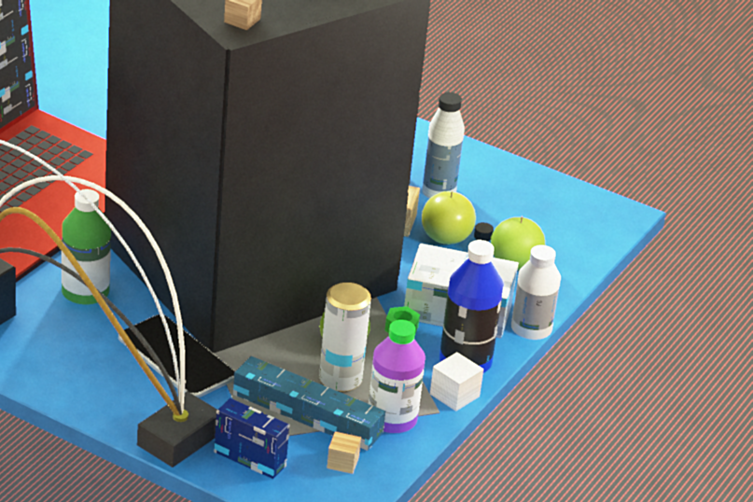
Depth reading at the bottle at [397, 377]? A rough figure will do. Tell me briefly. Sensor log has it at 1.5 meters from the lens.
The distance from the camera to the bottle at [397, 377] is 1.5 meters.
